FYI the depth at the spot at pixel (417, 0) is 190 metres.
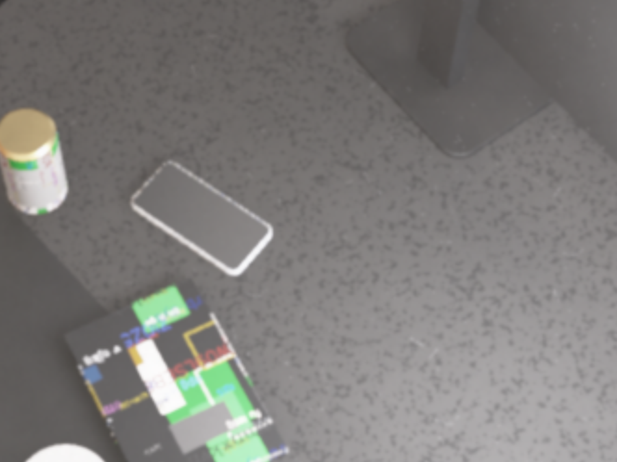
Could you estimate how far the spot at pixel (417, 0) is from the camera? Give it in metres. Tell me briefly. Roughly 1.93 metres. The 190 metres figure must have the wrong number or unit.
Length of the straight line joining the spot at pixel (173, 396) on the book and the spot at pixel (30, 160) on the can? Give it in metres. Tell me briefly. I get 0.29 metres.
